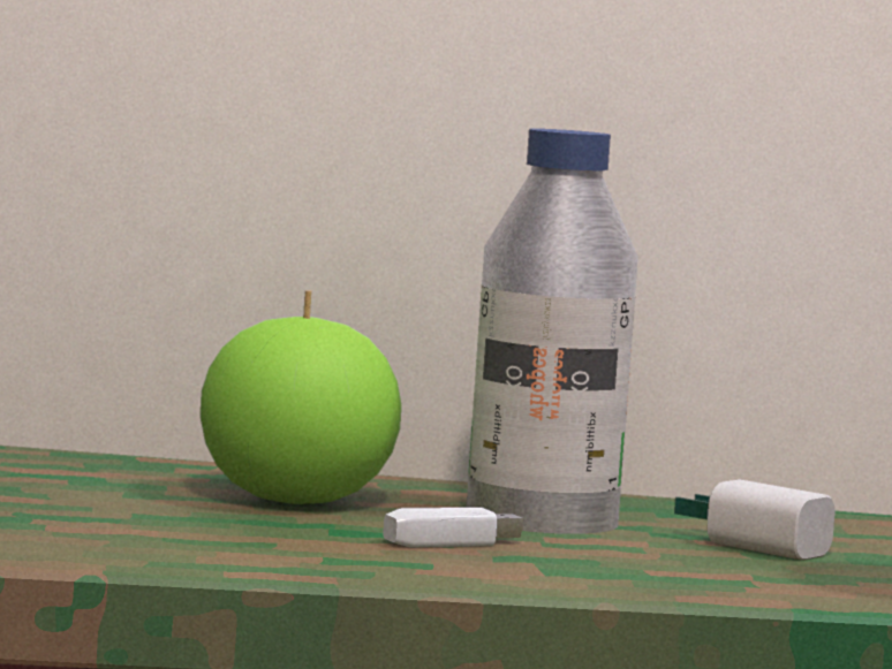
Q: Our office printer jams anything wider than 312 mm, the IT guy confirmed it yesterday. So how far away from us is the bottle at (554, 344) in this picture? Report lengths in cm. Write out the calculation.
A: Real size ≈ 14.5 cm
Edge pixels: (541, 532), (569, 130)
Size in pixels = sqrt((569 - 541)^2 + (532 - 130)^2) = 403 px
Focal length ≈ 3120 px
Distance = focal length * real size / size in pixels = 3120 * 14.5 / 403 = 112.3 cm
